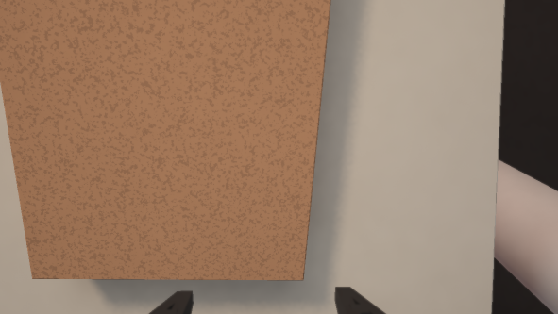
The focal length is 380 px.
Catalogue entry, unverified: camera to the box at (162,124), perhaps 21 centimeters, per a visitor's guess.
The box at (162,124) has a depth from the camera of 19.3 centimeters.
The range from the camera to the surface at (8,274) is 26.1 centimeters.
